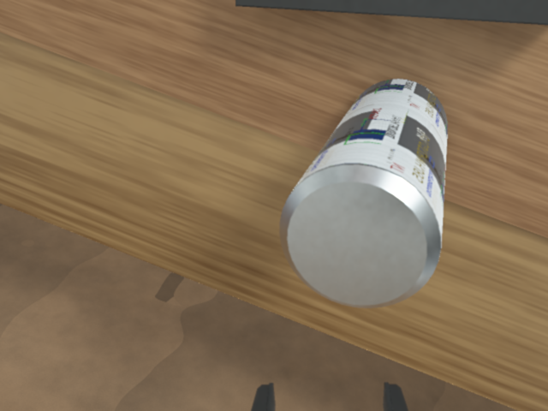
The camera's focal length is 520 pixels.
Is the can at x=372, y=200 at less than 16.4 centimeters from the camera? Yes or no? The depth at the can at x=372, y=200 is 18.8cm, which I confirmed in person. no
